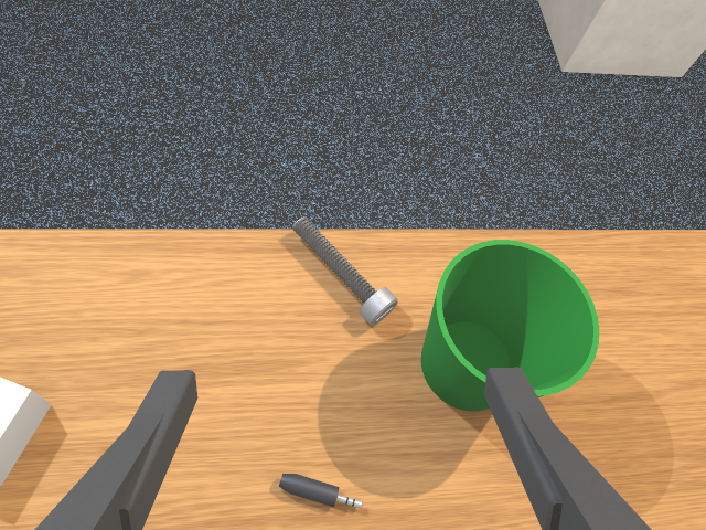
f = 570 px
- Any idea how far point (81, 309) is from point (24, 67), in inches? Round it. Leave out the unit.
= 48
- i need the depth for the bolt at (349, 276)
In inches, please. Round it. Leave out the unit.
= 14
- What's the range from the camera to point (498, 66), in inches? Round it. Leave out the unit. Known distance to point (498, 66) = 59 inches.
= 59
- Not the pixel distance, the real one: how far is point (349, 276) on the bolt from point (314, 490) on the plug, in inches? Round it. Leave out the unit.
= 5
